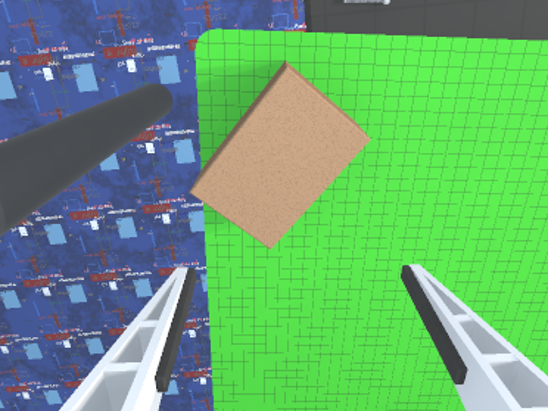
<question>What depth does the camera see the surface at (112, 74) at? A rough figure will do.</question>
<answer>108 centimeters</answer>
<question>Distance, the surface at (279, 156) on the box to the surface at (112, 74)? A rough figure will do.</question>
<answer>102 centimeters</answer>
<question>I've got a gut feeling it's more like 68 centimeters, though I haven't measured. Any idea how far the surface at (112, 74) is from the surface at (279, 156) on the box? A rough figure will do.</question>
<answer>102 centimeters</answer>
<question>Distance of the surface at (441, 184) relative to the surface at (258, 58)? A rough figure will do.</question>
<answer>14 centimeters</answer>
